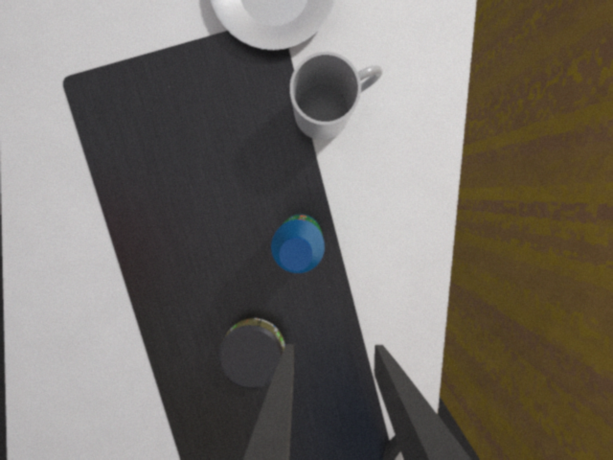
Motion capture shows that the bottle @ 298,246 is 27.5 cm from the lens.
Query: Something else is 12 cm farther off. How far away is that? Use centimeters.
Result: It works out to 39.5 cm.
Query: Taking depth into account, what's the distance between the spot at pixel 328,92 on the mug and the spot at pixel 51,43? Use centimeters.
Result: 29.4 cm
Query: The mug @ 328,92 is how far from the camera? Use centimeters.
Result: That's 38.9 cm.
